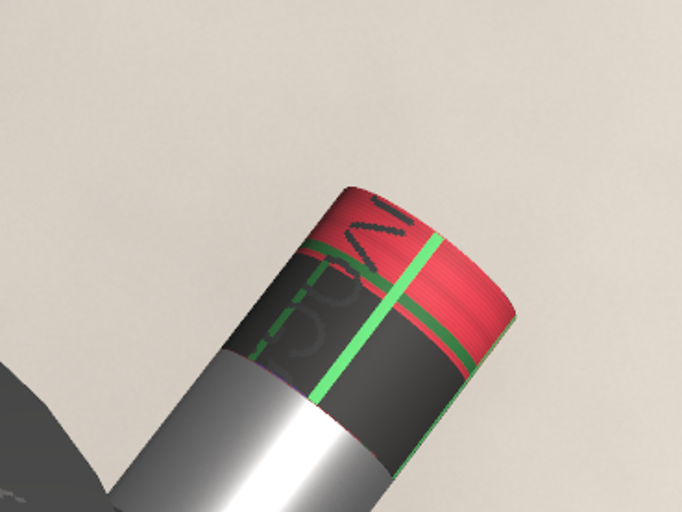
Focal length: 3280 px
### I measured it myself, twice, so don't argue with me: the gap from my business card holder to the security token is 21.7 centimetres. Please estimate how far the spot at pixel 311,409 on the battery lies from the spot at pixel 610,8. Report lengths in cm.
9.2

